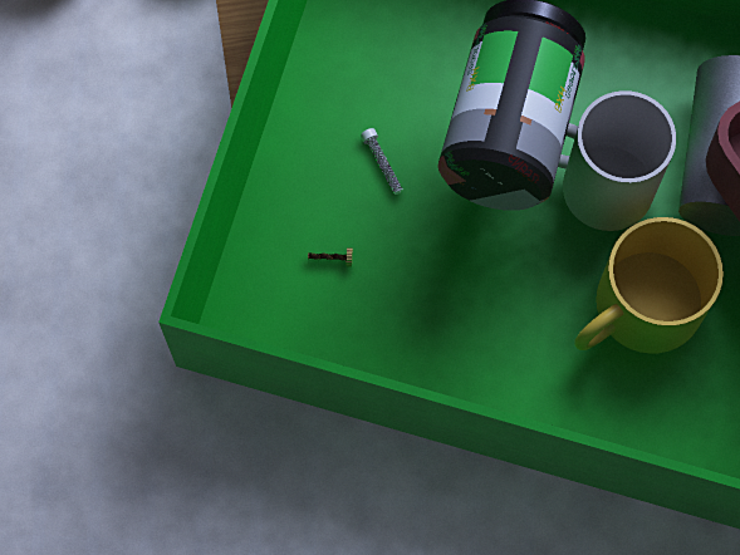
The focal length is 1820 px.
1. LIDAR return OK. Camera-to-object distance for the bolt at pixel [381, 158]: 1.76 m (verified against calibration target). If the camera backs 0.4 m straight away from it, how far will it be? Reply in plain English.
That would be 2.16 m.
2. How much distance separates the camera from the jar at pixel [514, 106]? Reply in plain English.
The distance between the lens and the jar at pixel [514, 106] is 1.57 m.
